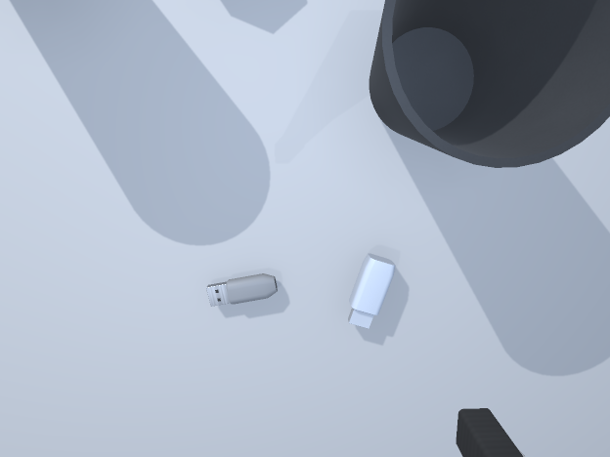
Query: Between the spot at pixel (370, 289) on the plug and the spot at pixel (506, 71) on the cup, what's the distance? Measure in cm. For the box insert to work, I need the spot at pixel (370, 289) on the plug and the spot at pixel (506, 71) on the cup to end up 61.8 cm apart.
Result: about 12.6 cm
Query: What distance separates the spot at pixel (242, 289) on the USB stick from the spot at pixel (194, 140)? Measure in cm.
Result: about 8.7 cm
